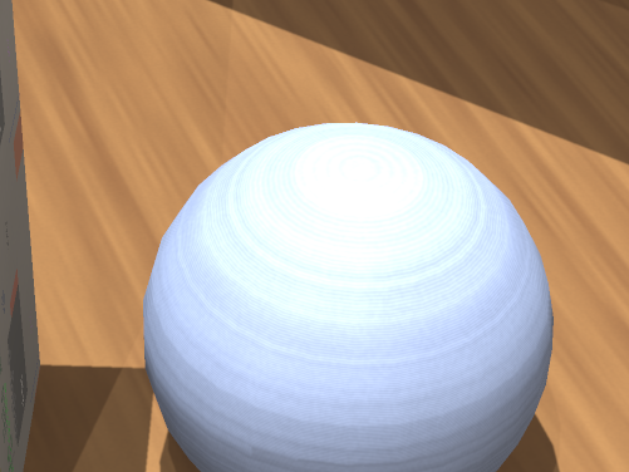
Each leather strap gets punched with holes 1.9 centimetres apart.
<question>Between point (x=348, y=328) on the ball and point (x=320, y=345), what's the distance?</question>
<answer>approximately 0.5 centimetres</answer>
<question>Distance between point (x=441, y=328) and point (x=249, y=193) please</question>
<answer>approximately 3.6 centimetres</answer>
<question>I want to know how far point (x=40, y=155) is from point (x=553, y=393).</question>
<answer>approximately 12 centimetres</answer>
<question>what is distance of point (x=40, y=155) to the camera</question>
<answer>approximately 38.6 centimetres</answer>
